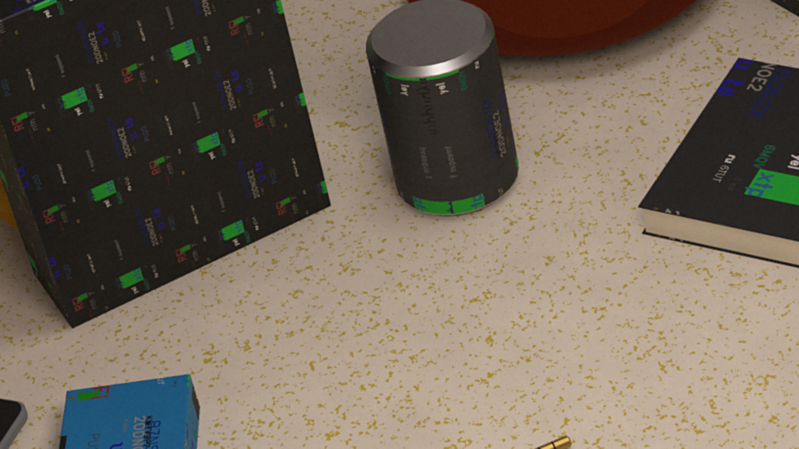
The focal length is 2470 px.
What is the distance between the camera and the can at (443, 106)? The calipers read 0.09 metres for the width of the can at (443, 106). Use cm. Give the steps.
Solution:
Real size = 9.0 cm (given)
Edges: (382, 120), (505, 93)
Apparent size = √((505 - 382)² + (120 - 93)²) = 126 px
Depth = focal length · real size / apparent size = 2470 · 9.0 / 126 = 176.4 cm
